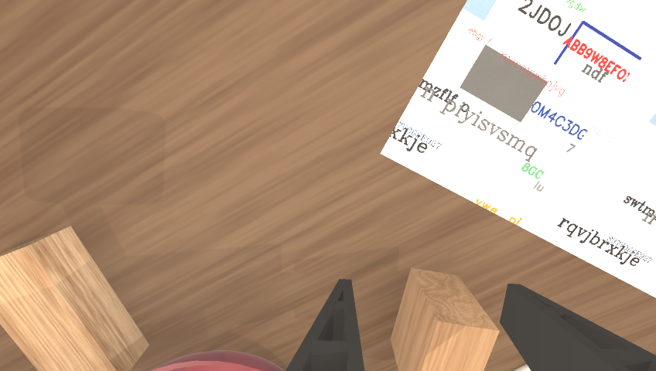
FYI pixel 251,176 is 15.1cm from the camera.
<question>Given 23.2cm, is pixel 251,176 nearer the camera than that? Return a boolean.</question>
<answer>true</answer>
